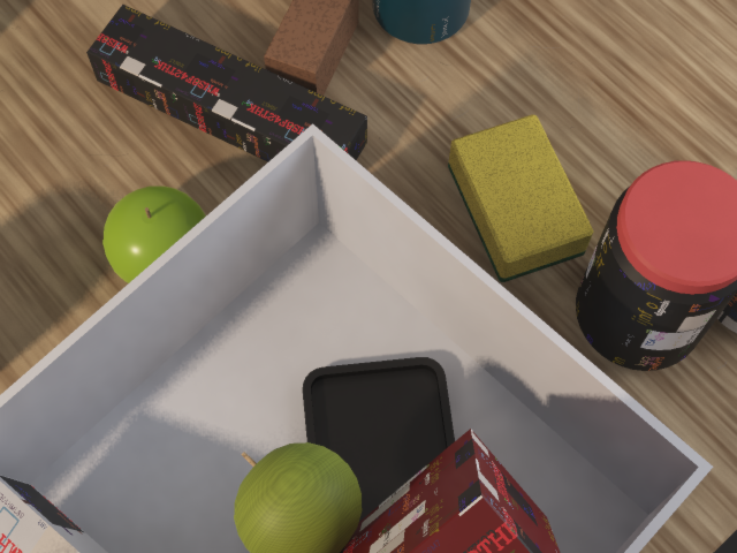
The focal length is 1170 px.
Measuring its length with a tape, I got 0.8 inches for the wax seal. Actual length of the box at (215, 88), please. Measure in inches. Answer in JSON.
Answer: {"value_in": 7.9}
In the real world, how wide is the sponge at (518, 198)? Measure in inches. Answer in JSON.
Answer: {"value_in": 2.7}
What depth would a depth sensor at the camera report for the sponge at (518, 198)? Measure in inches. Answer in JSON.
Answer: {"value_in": 30.5}
